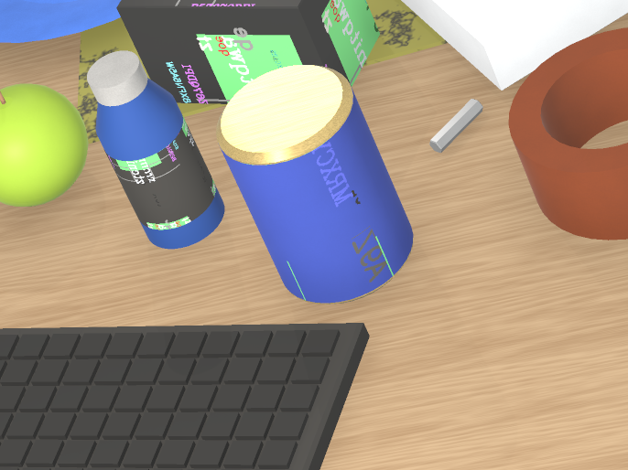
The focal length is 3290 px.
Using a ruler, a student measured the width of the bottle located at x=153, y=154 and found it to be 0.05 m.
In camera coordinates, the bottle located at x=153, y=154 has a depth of 1.94 m.
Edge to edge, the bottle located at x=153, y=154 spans 0.05 m.
